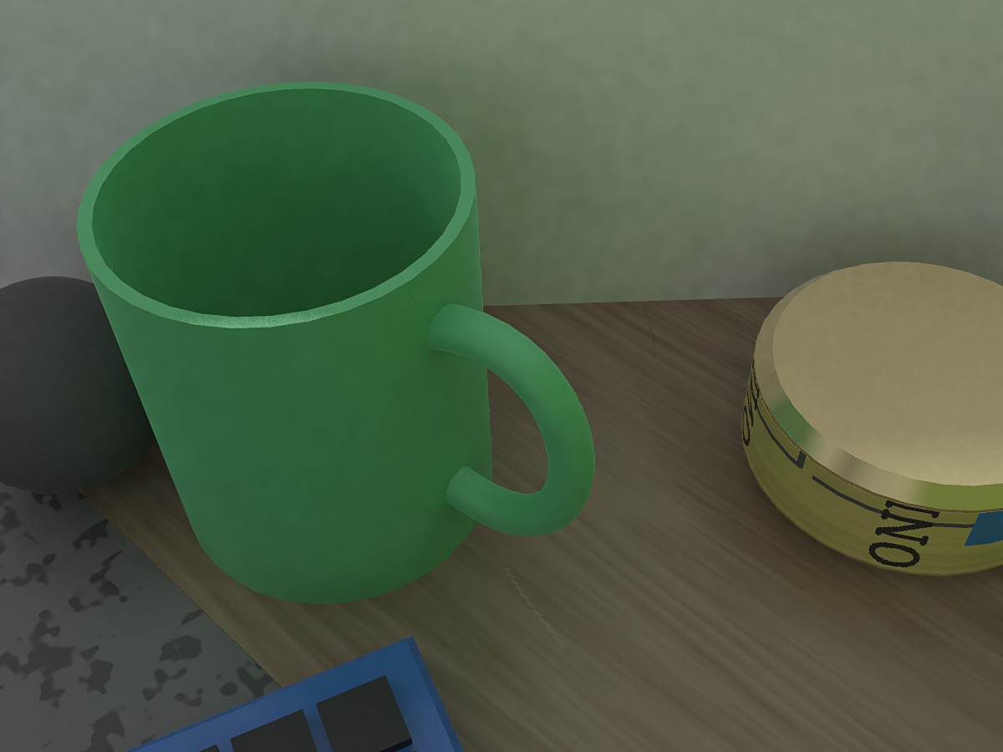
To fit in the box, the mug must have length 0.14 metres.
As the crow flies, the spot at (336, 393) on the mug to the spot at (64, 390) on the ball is 0.08 metres.
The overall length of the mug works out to 0.13 metres.
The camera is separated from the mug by 0.22 metres.
